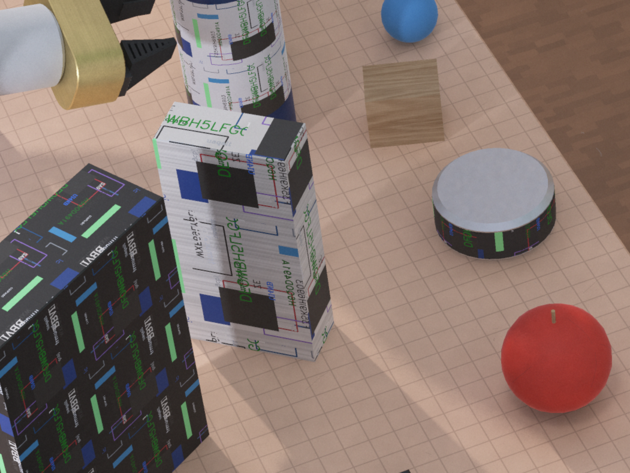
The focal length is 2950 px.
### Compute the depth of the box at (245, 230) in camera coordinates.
191 cm

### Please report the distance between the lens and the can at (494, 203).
203 cm

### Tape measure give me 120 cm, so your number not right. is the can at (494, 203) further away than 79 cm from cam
Yep

